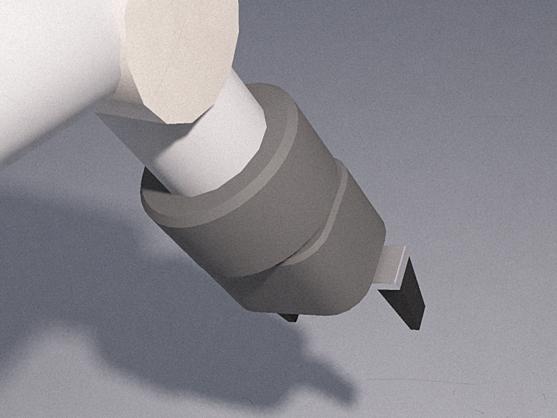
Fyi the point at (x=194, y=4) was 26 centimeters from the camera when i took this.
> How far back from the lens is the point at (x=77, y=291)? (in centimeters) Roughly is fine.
That's 85 centimeters.
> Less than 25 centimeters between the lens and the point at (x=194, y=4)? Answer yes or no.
No.
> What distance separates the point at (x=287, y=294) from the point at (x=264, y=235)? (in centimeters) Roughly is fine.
It comes to 5 centimeters.
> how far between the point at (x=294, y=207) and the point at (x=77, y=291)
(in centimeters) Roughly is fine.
I get 59 centimeters.
